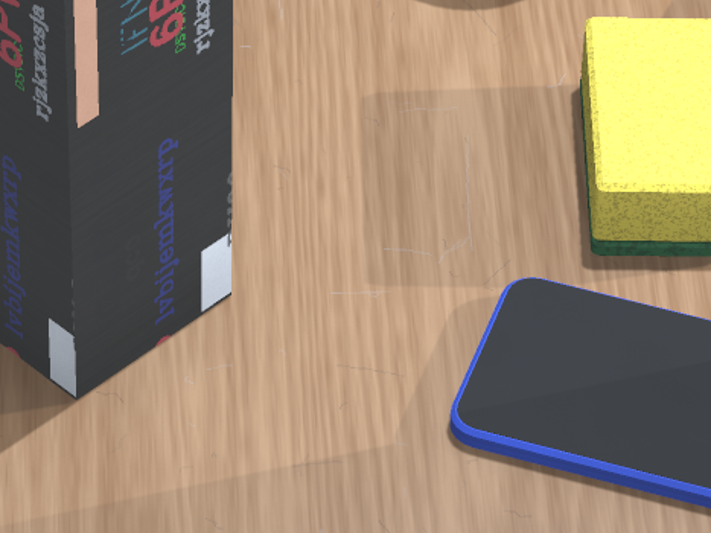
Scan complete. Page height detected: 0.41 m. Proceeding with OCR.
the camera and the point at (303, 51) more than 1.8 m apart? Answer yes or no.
no
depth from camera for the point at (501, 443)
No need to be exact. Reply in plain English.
The point at (501, 443) sits about 1.3 m away.
